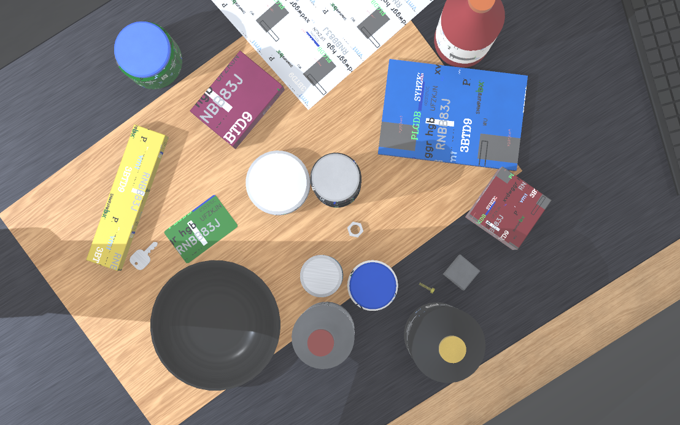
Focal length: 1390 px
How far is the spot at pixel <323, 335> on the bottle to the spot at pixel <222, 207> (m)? 0.37 metres
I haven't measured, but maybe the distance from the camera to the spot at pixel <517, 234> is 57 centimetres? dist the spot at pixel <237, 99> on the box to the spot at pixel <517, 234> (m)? 0.41 metres
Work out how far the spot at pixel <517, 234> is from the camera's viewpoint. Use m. Roughly 1.8 metres.
